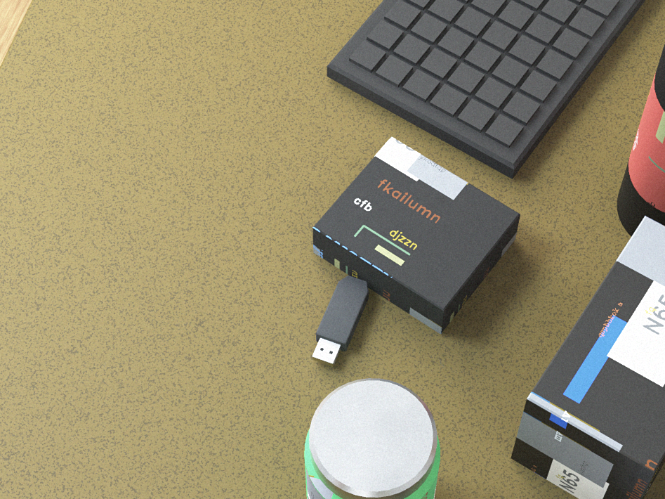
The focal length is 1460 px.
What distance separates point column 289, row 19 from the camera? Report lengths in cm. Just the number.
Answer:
90.4
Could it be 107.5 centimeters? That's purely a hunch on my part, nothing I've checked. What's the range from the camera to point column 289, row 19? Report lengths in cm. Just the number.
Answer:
90.4
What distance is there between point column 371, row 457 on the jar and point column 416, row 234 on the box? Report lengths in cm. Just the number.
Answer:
18.1
